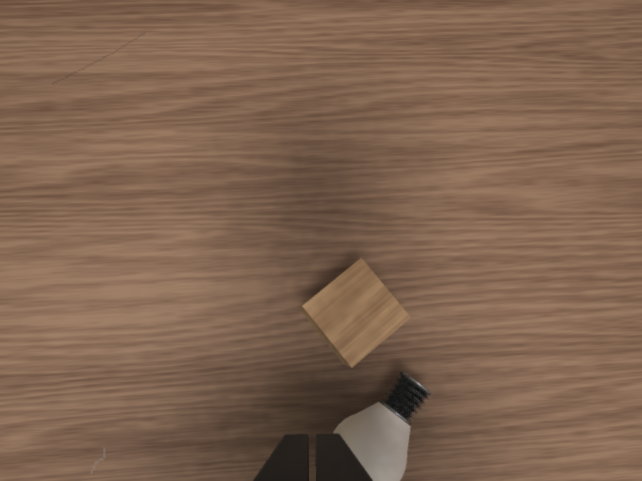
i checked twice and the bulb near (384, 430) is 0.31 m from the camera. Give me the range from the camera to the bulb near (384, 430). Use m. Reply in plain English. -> The stated value is 0.31 m.
